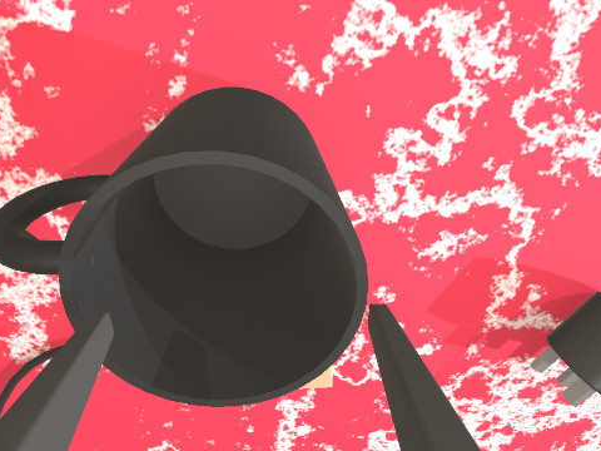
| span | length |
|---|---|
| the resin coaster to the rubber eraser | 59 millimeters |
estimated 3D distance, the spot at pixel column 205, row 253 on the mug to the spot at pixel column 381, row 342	119 millimeters
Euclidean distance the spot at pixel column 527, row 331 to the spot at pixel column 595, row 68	143 millimeters
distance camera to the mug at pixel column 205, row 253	195 millimeters
